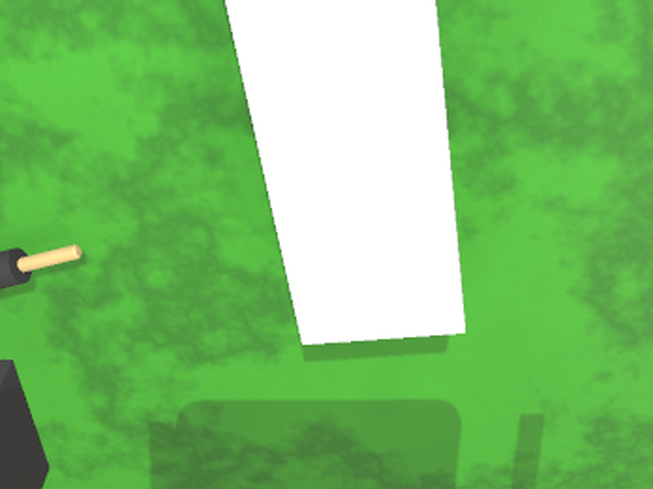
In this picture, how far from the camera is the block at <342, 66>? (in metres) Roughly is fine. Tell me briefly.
Close to 0.18 m.

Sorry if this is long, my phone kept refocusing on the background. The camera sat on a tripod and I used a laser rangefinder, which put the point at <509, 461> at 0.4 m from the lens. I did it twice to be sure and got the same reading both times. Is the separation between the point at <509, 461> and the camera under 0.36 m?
nope

